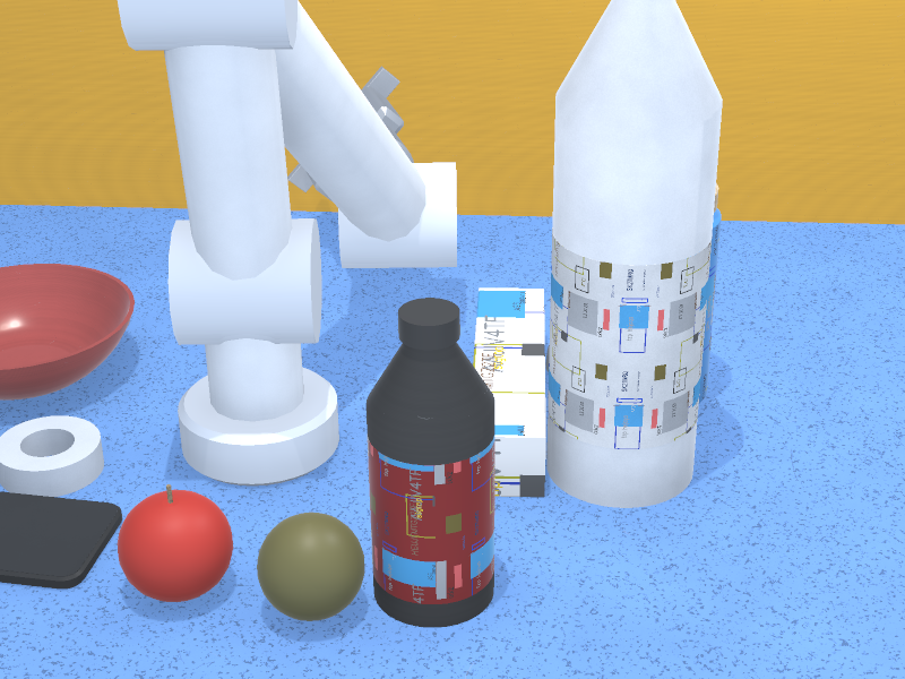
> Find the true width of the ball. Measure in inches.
2.1 inches
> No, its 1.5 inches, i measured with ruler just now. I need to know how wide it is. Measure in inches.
1.5 inches
